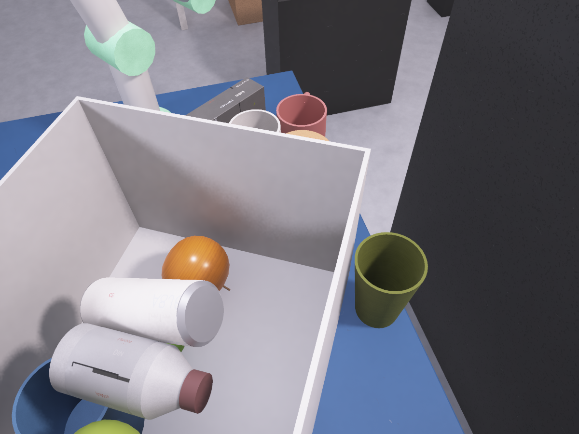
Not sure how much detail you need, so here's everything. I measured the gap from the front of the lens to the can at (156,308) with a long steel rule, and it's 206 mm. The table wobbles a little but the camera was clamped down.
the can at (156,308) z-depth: 206 mm.
